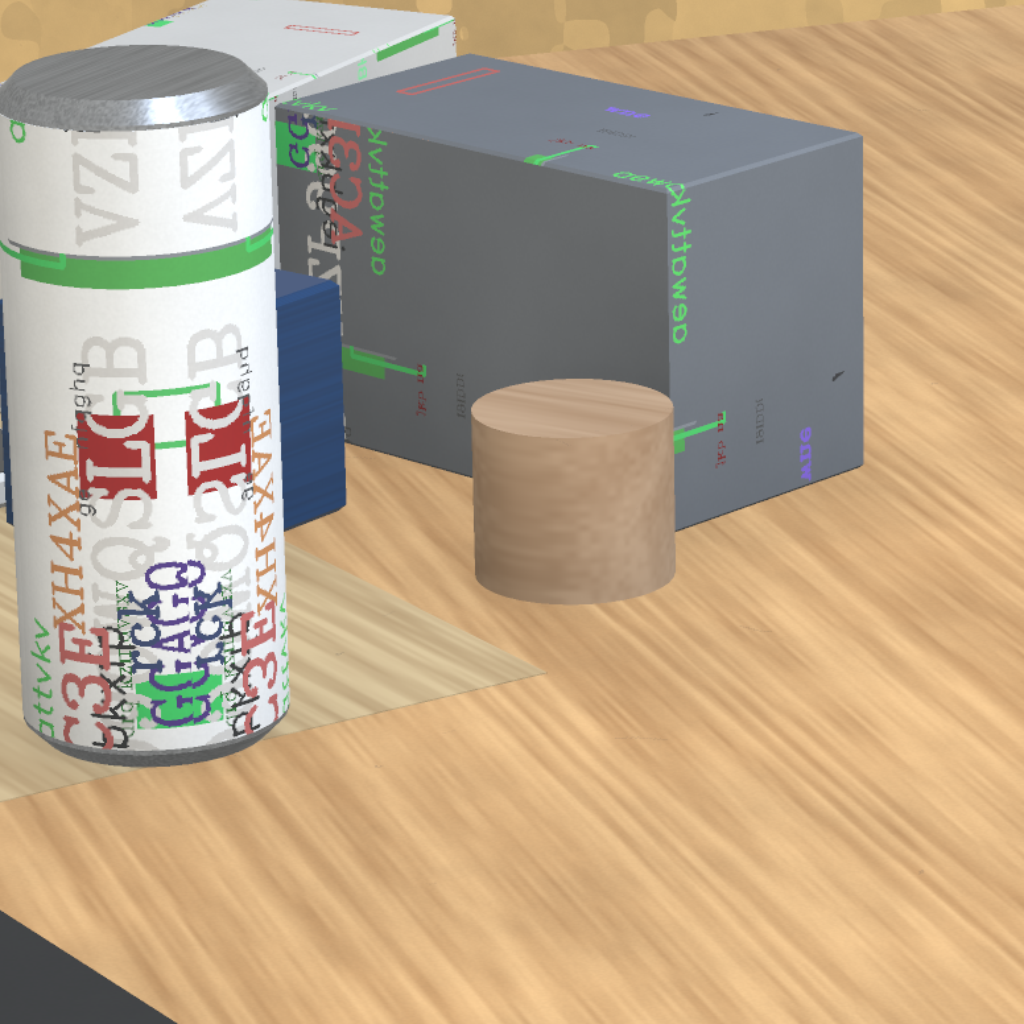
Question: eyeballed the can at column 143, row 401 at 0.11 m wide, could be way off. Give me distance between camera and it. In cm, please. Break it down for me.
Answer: Real span ≈ 5.2 cm
Edges: (8, 410), (279, 401)
Span in pixels = √((279 - 8)² + (410 - 401)²) = 271 px
Focal length ≈ 5680 px
Depth = focal length × real span / span in pixels = 5680 × 5.2 / 271 = 109.0 cm
